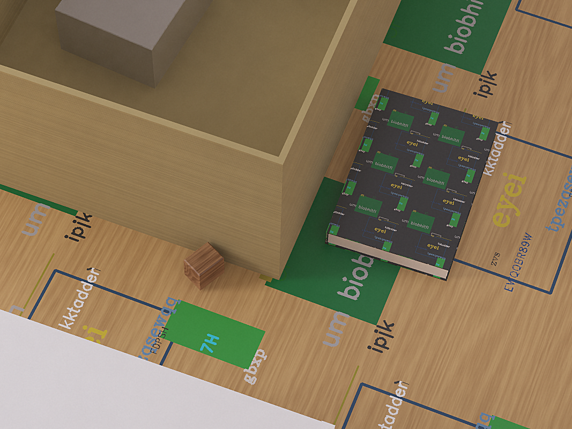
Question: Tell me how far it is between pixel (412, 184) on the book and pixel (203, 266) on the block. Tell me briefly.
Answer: Approximately 0.24 m.

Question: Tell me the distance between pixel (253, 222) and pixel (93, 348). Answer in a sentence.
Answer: It's about 0.3 m.

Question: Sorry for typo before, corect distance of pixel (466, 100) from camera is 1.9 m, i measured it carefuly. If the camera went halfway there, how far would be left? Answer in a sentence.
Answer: That would be 0.95 m.

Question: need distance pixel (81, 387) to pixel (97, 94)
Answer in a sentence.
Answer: It comes to 0.57 m.

